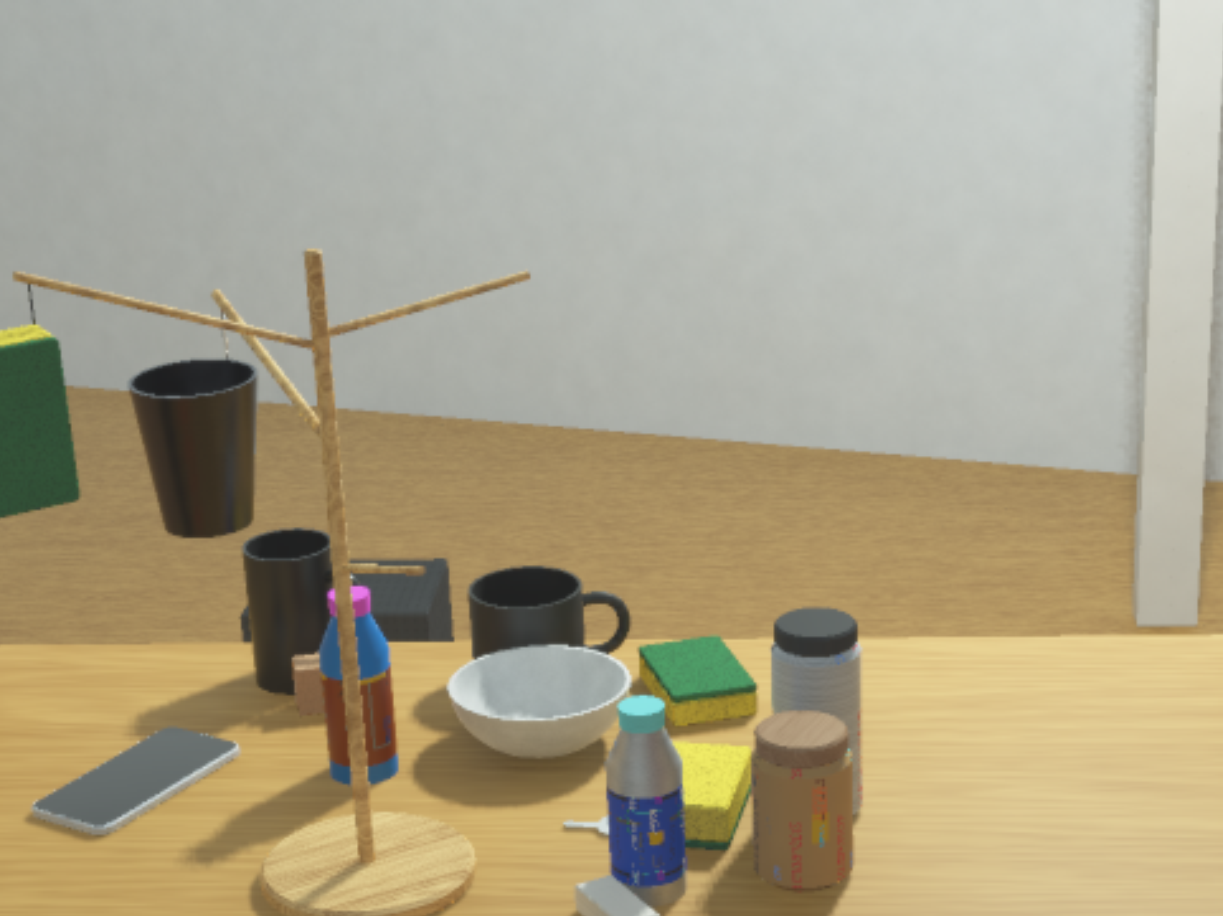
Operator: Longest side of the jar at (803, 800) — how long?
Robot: 0.12 meters.
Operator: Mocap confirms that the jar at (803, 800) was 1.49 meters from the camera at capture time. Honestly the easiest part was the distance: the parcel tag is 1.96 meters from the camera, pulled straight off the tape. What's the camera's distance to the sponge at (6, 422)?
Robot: 1.33 meters.
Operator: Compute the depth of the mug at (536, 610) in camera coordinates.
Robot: 1.78 meters.
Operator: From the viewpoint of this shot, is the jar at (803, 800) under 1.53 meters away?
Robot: Yes.
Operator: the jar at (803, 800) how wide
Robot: 0.06 meters.
